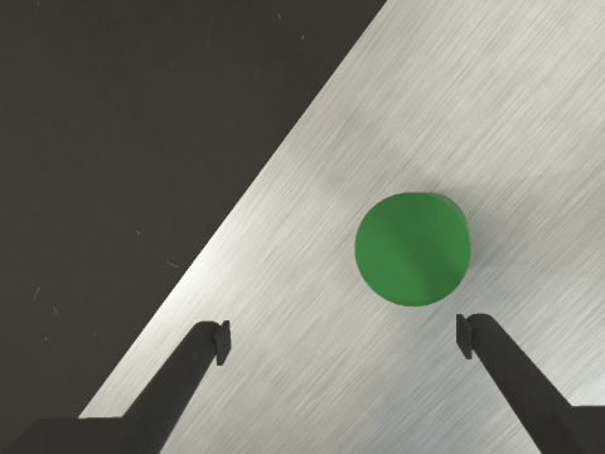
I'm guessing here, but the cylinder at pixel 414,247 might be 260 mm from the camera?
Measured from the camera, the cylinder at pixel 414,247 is 174 mm away.
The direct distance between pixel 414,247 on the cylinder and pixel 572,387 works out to 139 mm.
